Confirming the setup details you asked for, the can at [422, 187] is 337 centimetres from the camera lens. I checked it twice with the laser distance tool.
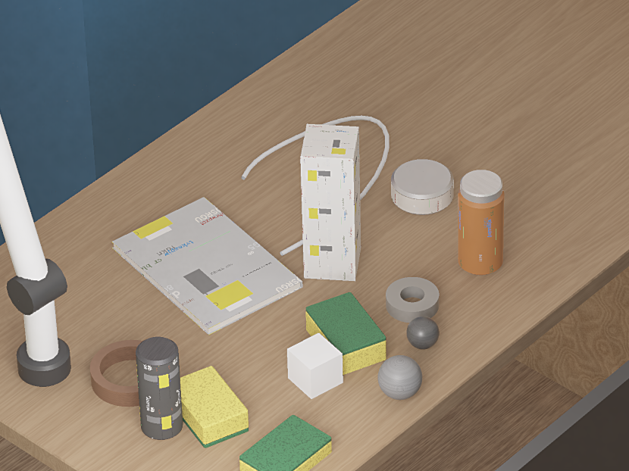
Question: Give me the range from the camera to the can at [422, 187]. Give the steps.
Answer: Distance from the camera = 337.0 cm (as stated)
No estimate is needed, so the answer is 337.0 cm.
